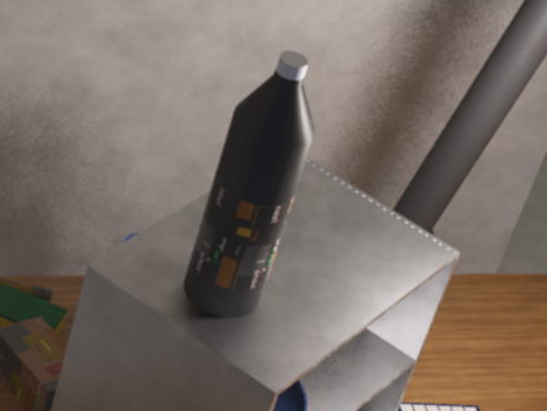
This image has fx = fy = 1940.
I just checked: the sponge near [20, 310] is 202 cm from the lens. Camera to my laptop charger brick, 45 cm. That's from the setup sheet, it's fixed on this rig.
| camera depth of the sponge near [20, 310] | 202 cm |
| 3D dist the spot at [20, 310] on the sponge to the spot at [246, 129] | 52 cm |
